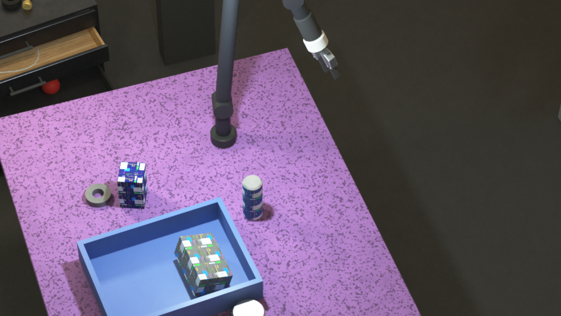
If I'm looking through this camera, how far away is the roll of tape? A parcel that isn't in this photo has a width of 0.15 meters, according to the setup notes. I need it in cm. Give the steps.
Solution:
True size ≈ 7.0 cm
Edges: (85, 195), (111, 195)
Size in pixels = 111 − 85 = 26 px
Focal length ≈ 1550 px
Depth = focal length × true size ÷ size in pixels = 1550 × 7.0 ÷ 26 = 417.3 cm
